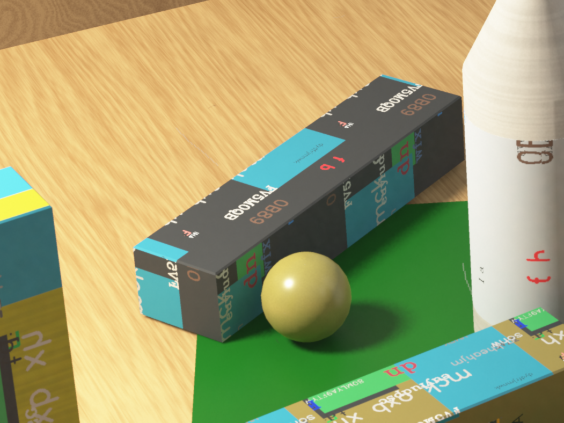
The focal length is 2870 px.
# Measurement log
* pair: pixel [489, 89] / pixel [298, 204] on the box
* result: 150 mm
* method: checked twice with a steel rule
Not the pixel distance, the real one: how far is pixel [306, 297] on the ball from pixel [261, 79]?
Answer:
~273 mm
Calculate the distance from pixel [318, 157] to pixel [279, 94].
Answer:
~146 mm
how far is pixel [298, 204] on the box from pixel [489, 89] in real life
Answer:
150 mm
